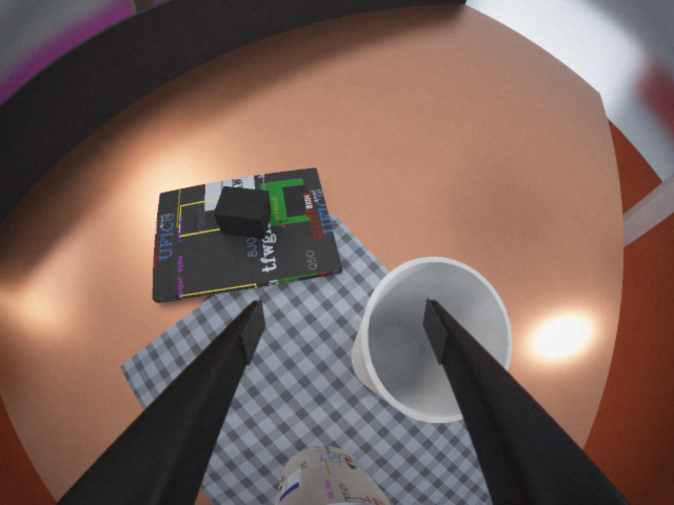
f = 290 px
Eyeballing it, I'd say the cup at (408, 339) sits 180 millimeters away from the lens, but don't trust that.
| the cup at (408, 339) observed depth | 231 millimeters |
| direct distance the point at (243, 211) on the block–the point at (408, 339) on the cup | 173 millimeters |
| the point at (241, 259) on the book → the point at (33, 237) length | 317 millimeters |
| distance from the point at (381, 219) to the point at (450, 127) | 215 millimeters |
